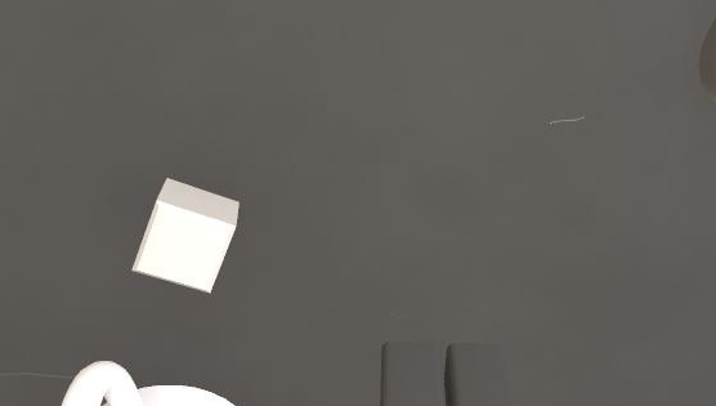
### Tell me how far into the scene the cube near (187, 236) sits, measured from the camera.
That's 20.6 cm.

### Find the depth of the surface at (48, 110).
21.2 cm.

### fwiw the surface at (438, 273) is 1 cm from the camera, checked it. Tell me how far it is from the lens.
Roughly 25 cm. The 1 cm figure must have the wrong number or unit.

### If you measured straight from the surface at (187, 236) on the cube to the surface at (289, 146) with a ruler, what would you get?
That's roughly 4.6 cm.

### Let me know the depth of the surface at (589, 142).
23.9 cm, roughly.

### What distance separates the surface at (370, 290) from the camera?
Its depth is about 24.9 cm.

